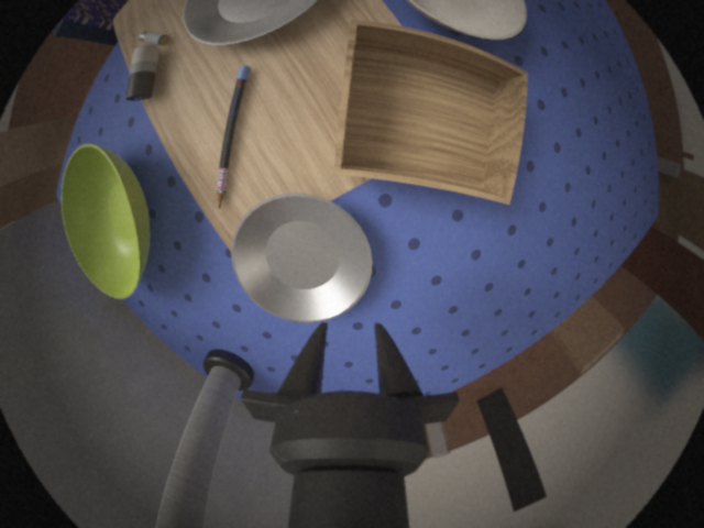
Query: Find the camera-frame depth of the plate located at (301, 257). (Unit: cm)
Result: 24.1 centimeters
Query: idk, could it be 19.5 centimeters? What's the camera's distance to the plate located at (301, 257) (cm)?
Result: 24.1 centimeters
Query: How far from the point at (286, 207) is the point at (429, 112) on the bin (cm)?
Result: 15.8 centimeters
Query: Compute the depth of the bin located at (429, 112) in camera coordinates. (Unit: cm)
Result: 17.6 centimeters
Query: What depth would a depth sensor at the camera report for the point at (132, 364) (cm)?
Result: 25.9 centimeters
